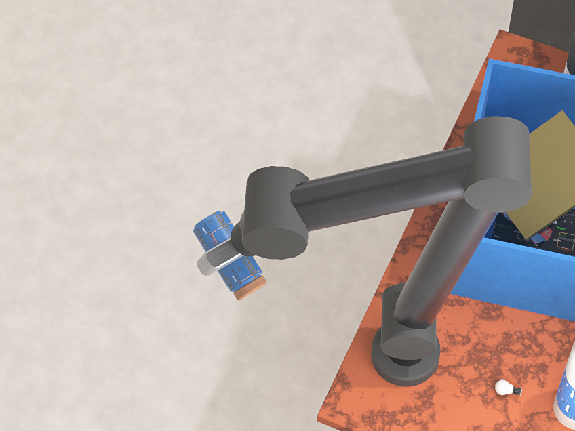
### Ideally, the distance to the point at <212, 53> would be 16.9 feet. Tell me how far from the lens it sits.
Roughly 13.6 feet

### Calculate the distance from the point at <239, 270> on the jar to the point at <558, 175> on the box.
Roughly 2.2 feet

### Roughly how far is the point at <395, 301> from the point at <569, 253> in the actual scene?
Roughly 1.4 feet

